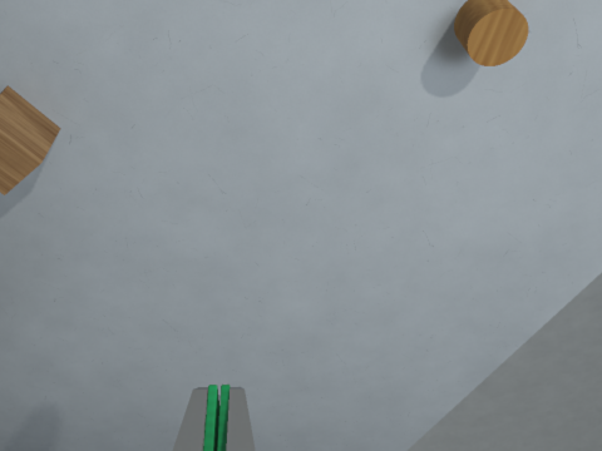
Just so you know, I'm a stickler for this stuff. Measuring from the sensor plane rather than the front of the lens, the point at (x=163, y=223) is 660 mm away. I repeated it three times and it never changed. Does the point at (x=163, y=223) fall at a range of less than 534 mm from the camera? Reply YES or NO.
NO
